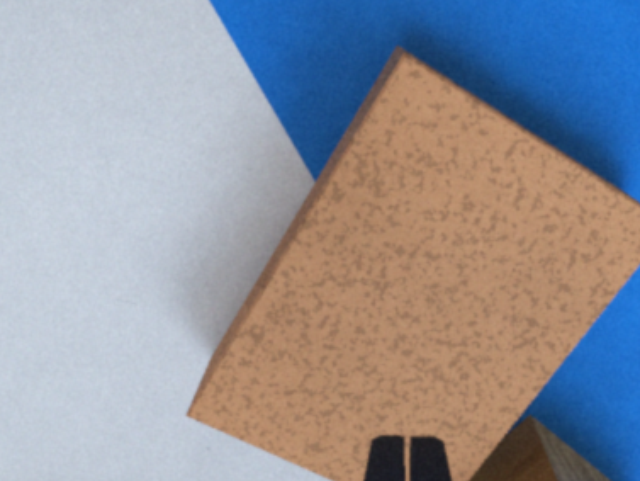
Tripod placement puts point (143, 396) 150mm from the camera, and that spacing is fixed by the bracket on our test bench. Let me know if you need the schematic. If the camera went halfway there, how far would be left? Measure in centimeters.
7.5
